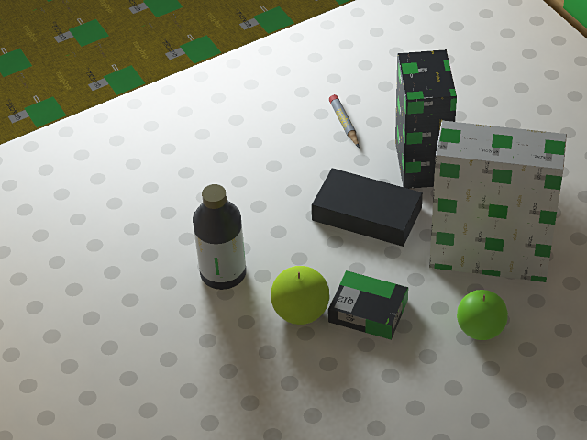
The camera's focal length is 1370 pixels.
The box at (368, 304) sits 1.7 metres from the camera.
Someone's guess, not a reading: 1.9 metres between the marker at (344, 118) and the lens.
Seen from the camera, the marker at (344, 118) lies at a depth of 2 metres.
